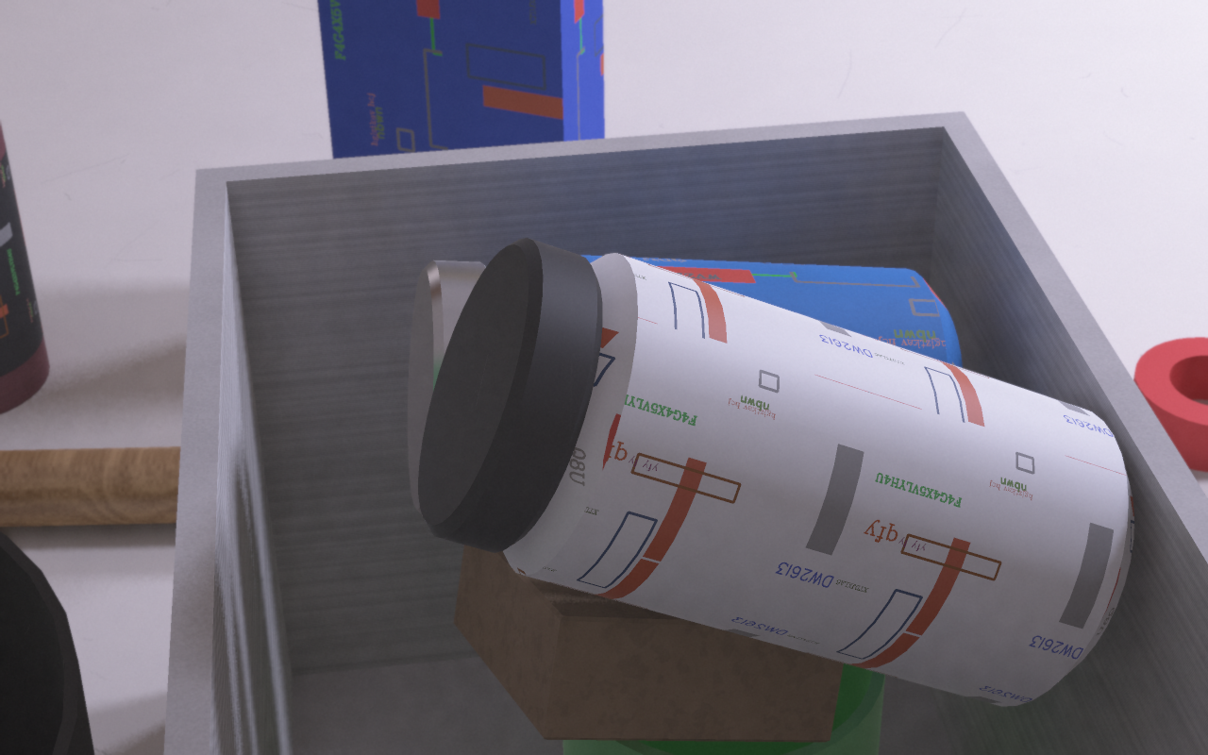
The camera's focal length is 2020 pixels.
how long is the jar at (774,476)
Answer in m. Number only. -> 0.142
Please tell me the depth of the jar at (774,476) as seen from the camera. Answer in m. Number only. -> 0.375
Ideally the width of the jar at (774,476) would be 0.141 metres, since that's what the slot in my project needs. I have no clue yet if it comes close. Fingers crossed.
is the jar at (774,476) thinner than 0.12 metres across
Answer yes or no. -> yes
